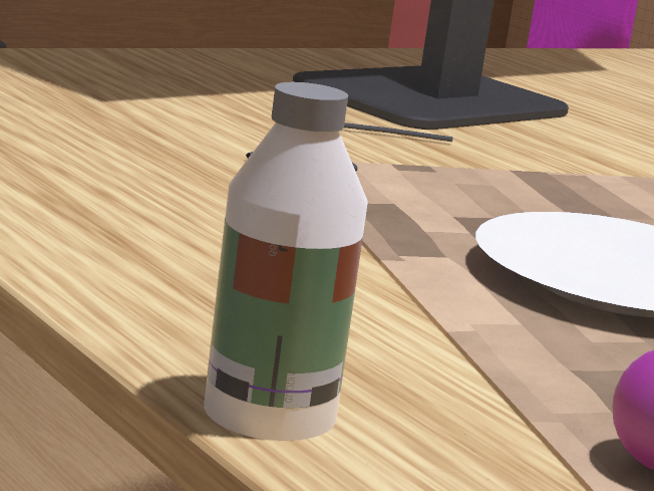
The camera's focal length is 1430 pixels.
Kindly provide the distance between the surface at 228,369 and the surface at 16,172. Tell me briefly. Somewhere around 14.5 inches.
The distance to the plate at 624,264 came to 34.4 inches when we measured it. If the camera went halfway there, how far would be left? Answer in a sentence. It works out to 17.2 inches.
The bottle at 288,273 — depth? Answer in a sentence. The camera is 22.6 inches from the bottle at 288,273.
